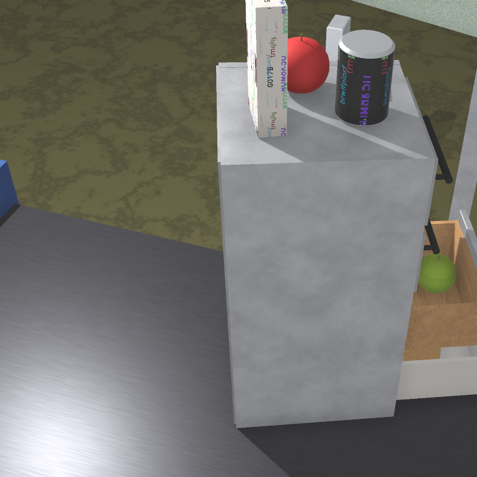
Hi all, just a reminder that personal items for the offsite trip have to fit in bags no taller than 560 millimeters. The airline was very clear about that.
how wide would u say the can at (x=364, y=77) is 71 millimeters.
